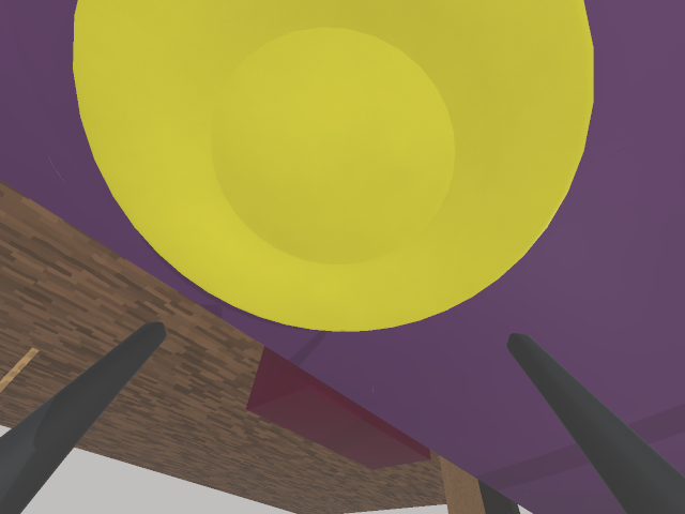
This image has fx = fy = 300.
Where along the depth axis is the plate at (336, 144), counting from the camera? ~15.7 cm
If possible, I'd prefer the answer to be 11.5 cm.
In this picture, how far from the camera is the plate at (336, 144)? ~15.7 cm
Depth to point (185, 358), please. ~186.4 cm
